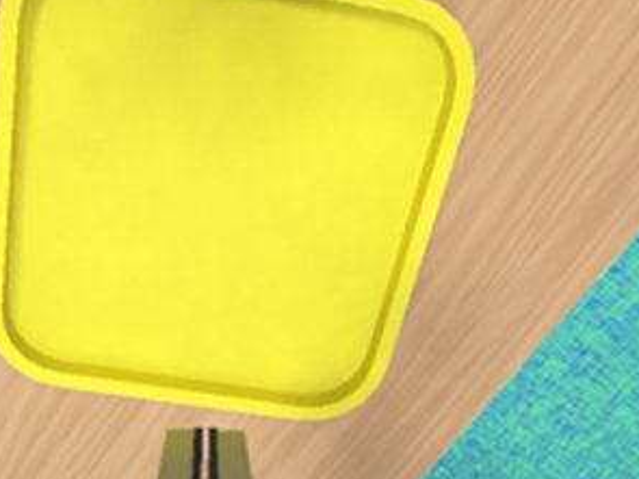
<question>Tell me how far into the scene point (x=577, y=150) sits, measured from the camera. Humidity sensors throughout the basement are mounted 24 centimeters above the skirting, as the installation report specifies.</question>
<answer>33 centimeters.</answer>
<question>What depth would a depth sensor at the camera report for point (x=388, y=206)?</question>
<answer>32 centimeters.</answer>
